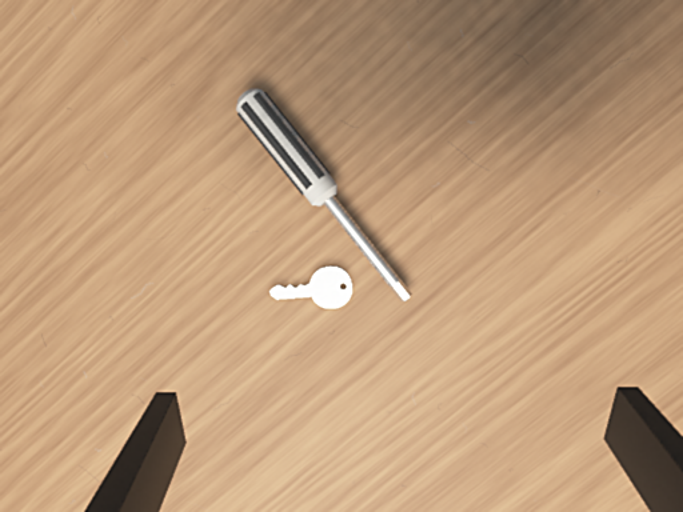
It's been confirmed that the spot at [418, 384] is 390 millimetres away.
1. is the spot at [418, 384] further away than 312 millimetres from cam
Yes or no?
yes
